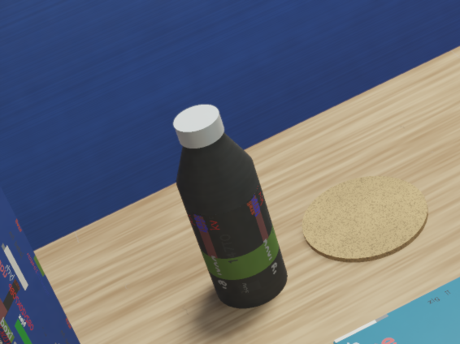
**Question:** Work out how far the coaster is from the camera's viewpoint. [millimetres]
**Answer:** 730

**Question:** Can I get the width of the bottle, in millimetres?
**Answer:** 52

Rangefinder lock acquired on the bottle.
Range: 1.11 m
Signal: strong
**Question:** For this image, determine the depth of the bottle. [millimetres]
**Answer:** 1110

